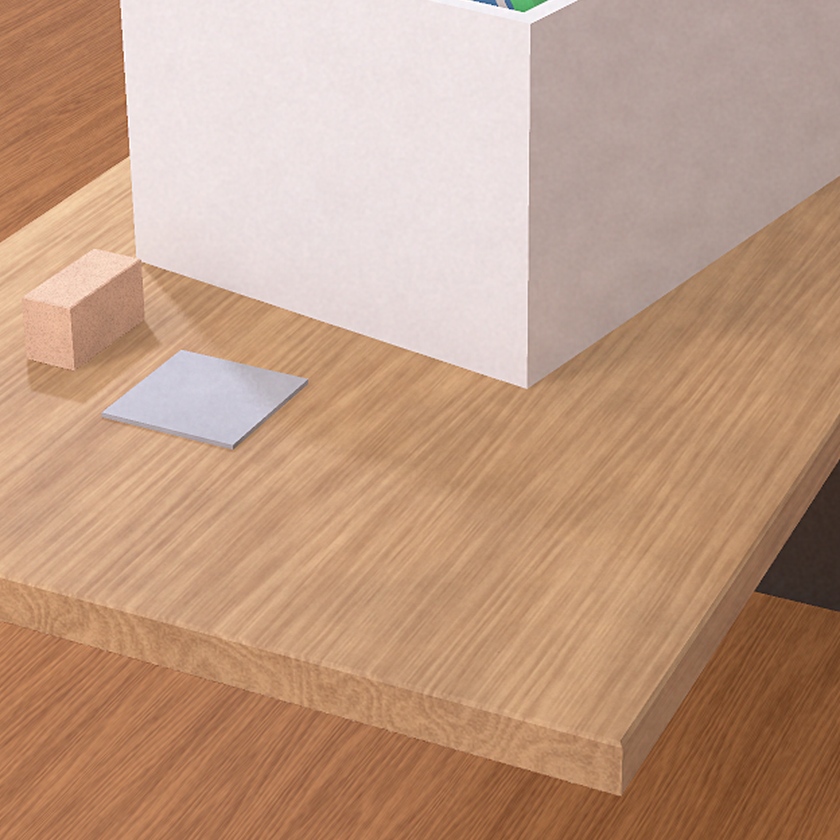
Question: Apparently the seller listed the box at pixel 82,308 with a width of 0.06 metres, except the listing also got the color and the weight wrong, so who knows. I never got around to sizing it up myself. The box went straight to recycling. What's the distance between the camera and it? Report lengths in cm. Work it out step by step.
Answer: Real span: about 5.1 cm
Endpoints: (59, 273), (108, 344)
Span in pixels = sqrt((108 - 59)^2 + (344 - 273)^2) = 86 px
Focal length: about 2480 px
Distance = focal length * real span / span in pixels = 2480 * 5.1 / 86 = 147.1 cm
